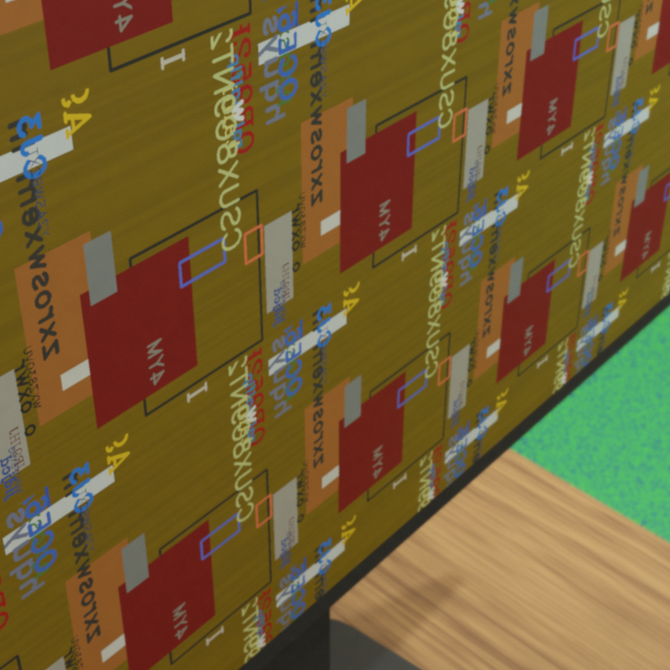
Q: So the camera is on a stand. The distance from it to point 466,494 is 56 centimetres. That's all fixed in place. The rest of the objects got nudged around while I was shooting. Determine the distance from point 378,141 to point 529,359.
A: ~13.4 centimetres
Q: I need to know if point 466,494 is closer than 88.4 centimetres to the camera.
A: yes
